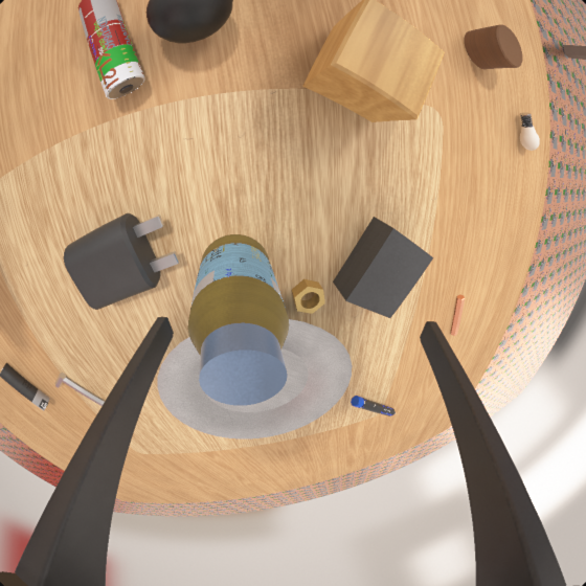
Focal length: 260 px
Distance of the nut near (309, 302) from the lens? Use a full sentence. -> The nut near (309, 302) has a depth from the camera of 17.4 cm.
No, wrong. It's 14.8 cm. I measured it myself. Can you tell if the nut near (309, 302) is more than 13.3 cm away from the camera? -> Yes.
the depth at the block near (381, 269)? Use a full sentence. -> In camera coordinates, the block near (381, 269) has a depth of 12.5 cm.
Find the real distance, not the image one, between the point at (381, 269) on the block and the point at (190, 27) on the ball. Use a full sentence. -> The point at (381, 269) on the block and the point at (190, 27) on the ball are 13.7 cm apart.
